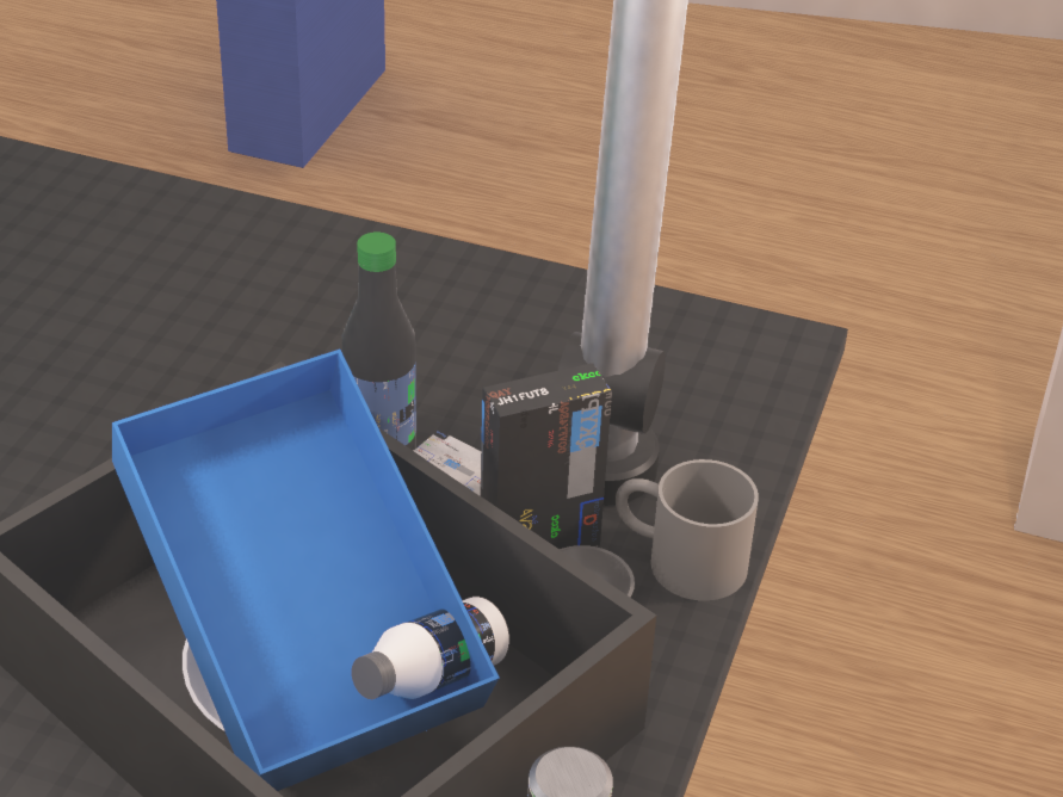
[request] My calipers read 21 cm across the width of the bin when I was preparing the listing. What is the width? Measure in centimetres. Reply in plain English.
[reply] You said it's 21 cm.
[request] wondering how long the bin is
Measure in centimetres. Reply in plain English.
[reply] 32 cm end to end.
